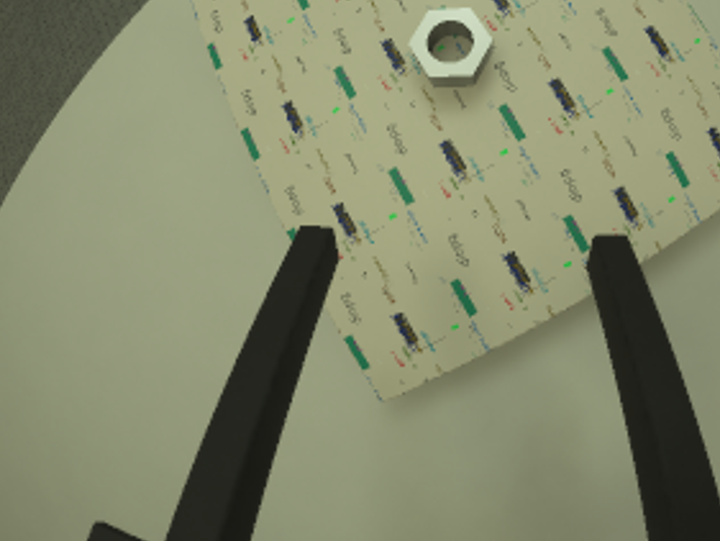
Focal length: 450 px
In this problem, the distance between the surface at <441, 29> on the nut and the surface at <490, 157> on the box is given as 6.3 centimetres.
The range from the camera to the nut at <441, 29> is 17.9 centimetres.
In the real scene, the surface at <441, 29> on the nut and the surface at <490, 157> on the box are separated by 6.3 centimetres, point to point.
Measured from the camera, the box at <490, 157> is 19 centimetres away.
